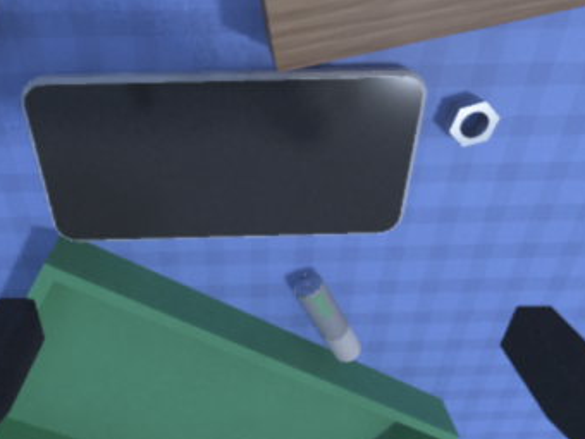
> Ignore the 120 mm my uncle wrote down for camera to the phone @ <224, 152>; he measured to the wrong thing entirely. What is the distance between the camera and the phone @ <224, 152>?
165 mm.
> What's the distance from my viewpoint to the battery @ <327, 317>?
213 mm.
